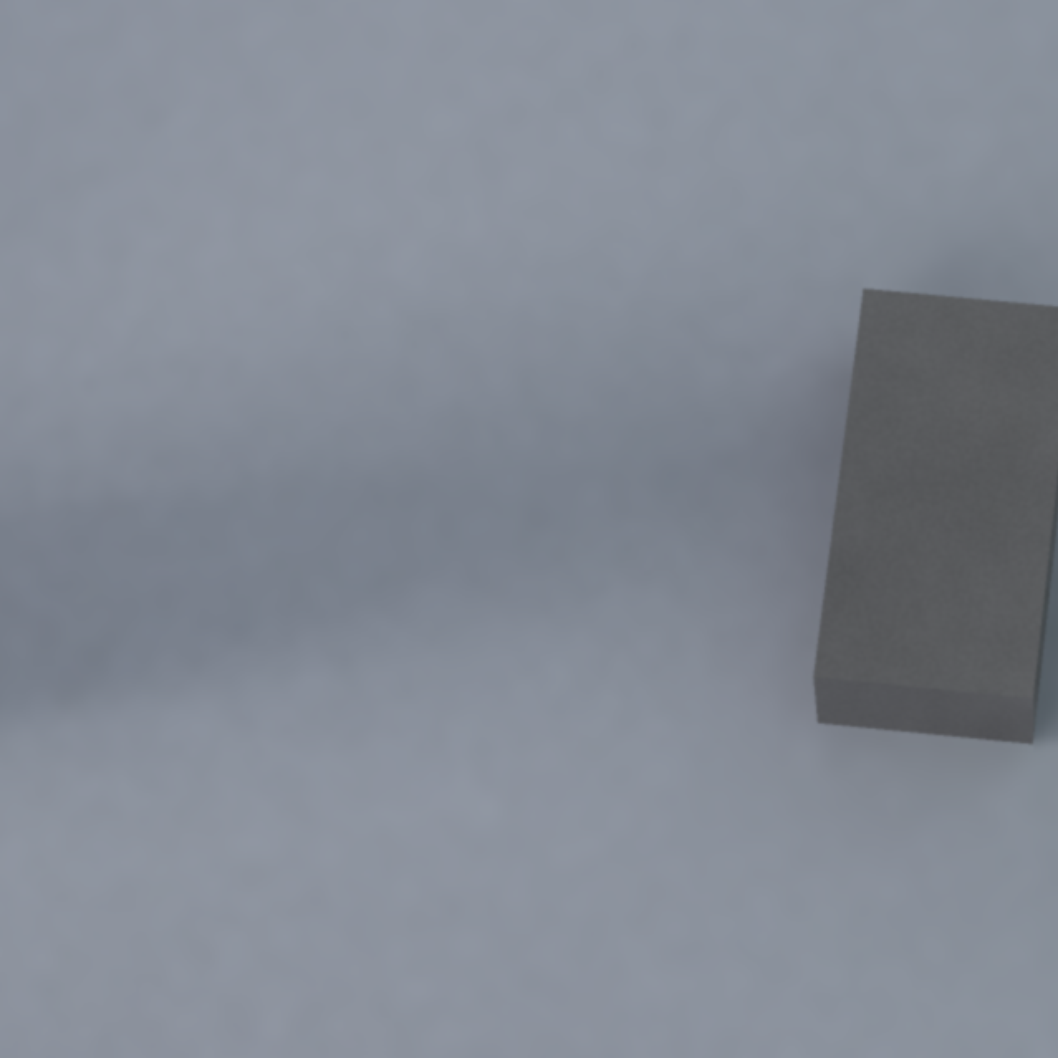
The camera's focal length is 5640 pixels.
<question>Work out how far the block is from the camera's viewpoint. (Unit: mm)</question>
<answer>Roughly 872 mm.</answer>
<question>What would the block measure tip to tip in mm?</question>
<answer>close to 69 mm</answer>
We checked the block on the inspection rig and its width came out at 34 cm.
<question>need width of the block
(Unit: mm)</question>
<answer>Roughly 34 mm. The 34 cm figure must have the wrong number or unit.</answer>
